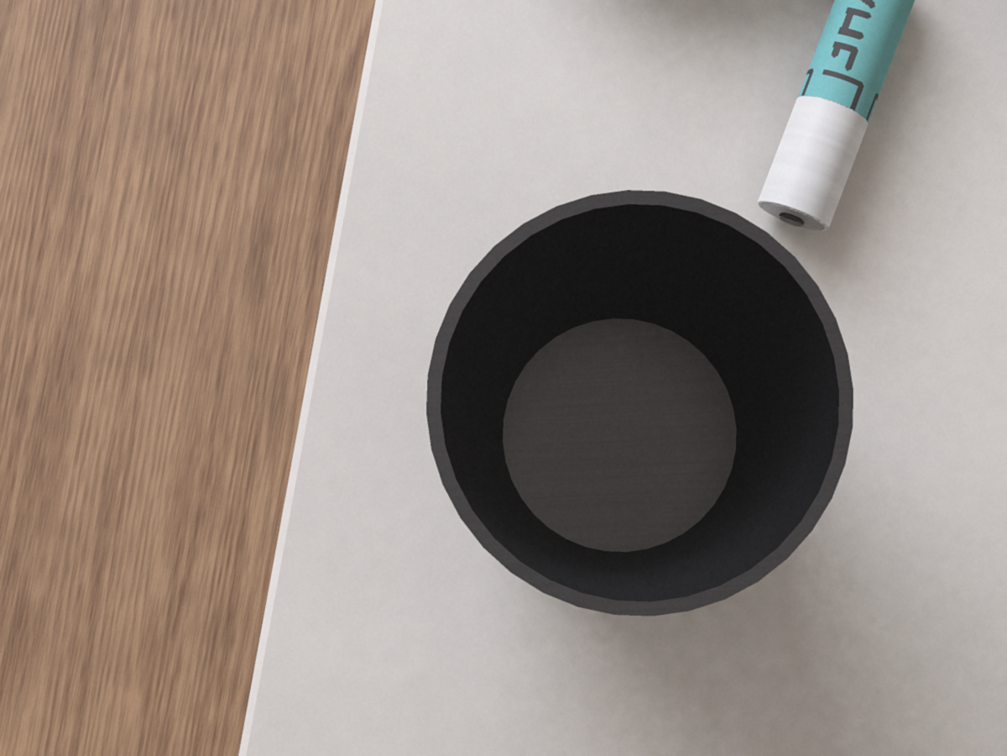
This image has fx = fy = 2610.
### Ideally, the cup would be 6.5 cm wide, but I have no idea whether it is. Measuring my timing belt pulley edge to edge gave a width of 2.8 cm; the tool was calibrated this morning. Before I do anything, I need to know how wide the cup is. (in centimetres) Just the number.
8.9

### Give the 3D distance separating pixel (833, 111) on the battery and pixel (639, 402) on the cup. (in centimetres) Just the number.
8.4

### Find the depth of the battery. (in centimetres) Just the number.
62.4

